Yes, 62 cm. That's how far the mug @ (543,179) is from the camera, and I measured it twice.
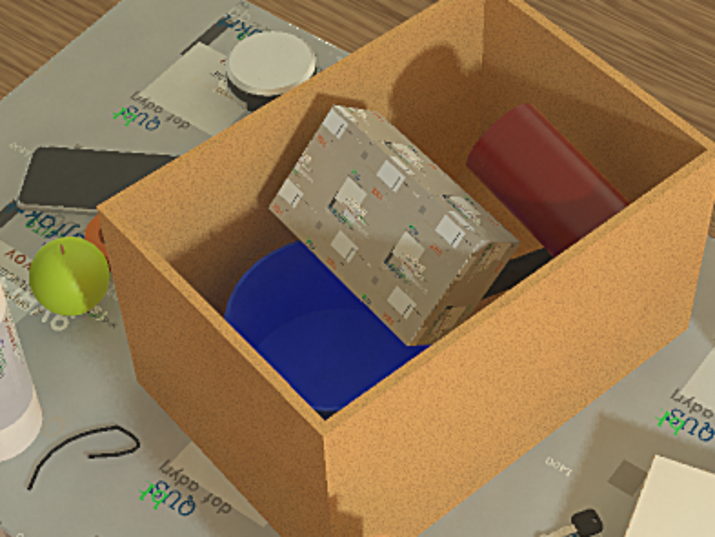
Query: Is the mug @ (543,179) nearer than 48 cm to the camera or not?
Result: no
